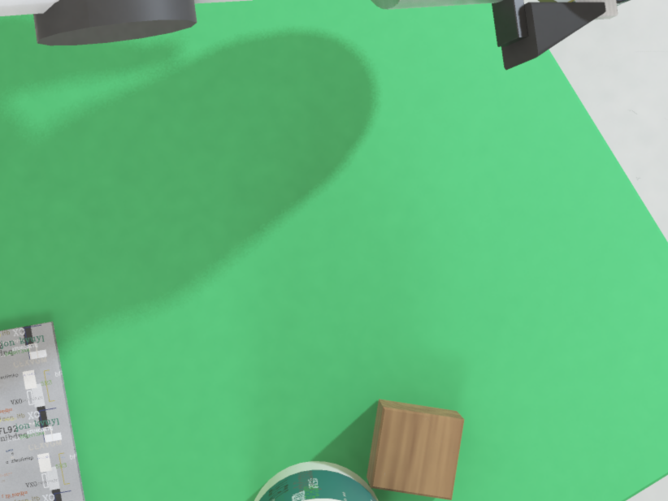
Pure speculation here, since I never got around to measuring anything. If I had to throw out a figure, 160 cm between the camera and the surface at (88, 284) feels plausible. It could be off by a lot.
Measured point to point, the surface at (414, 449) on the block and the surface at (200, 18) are 31 cm apart.
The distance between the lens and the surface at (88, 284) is 116 cm.
